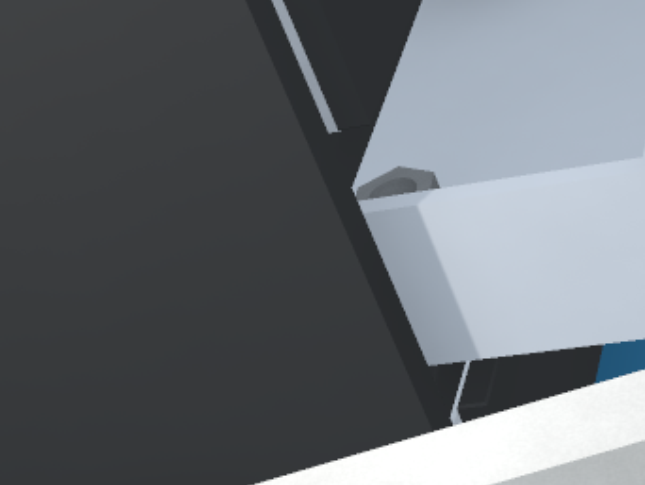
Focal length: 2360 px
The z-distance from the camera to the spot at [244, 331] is 833 millimeters.
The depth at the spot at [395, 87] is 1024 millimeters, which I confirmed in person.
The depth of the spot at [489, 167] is 947 millimeters.
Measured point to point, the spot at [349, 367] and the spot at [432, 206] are 65 millimeters apart.
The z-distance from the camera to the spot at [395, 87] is 1024 millimeters.
